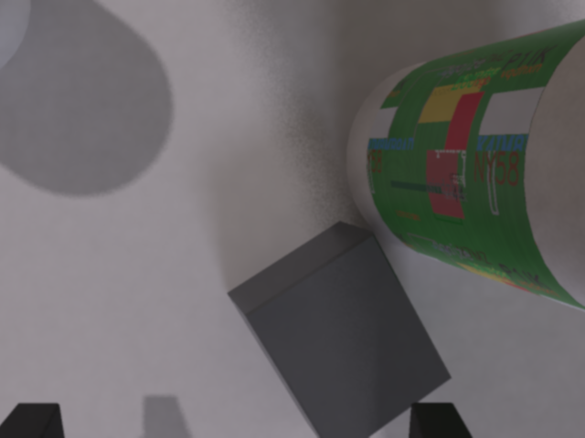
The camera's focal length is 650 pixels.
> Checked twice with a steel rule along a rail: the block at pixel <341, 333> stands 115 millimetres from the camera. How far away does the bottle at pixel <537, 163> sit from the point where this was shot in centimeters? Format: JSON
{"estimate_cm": 7.3}
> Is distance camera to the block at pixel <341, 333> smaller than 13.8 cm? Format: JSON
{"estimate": true}
